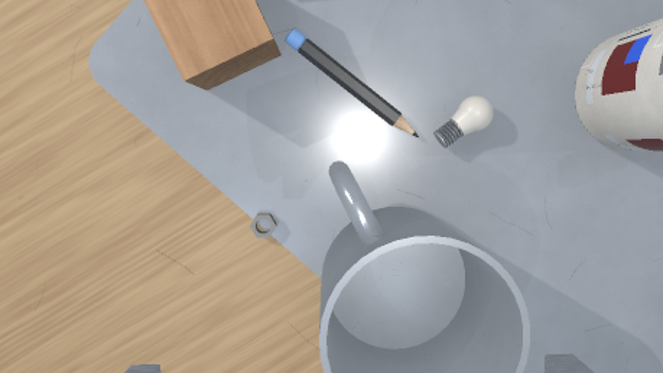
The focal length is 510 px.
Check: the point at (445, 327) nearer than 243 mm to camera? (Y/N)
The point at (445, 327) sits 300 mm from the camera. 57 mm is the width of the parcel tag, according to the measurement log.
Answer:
N
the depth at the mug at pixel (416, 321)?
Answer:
300 mm
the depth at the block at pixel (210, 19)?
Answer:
241 mm
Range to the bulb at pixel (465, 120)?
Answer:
276 mm
